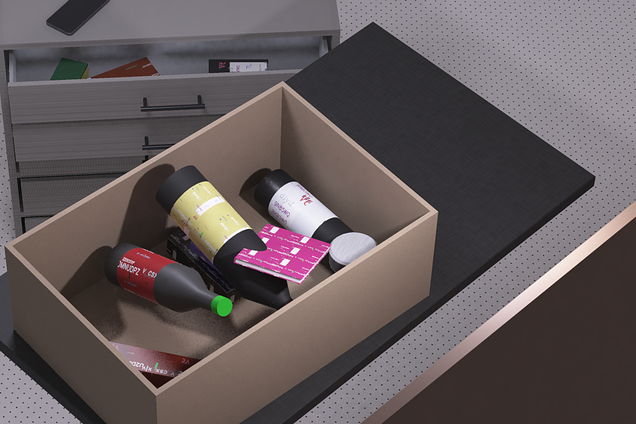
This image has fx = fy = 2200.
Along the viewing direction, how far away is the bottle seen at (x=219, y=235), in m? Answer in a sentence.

Measured from the camera, the bottle seen at (x=219, y=235) is 3.65m away.

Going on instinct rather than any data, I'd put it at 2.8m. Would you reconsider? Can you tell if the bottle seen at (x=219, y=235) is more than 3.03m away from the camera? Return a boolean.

True

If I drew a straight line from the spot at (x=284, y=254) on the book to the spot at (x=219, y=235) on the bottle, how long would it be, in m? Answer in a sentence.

Measured in 3D, the distance from the spot at (x=284, y=254) on the book to the spot at (x=219, y=235) on the bottle is 0.11m.

